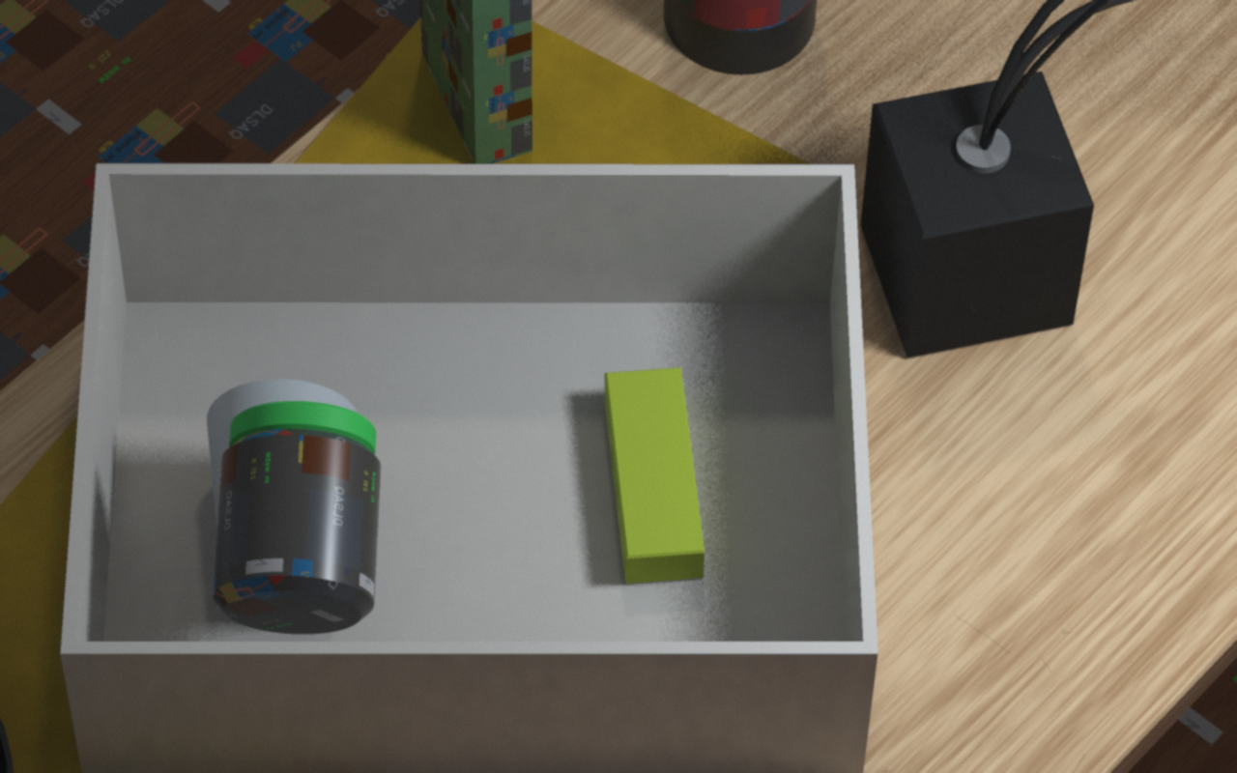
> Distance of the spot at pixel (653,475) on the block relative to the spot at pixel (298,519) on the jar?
About 24 cm apart.
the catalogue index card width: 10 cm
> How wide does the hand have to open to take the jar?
8 cm wide.
